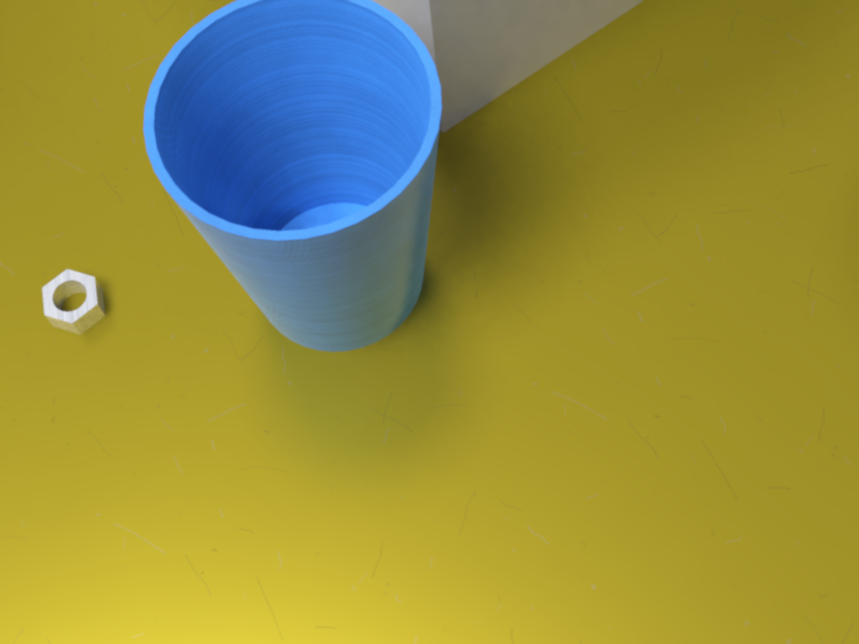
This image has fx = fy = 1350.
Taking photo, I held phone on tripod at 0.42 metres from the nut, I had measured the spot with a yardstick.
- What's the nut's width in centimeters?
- 1.9 centimetres
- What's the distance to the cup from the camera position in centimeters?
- 40.7 centimetres.
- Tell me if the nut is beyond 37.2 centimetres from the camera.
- yes
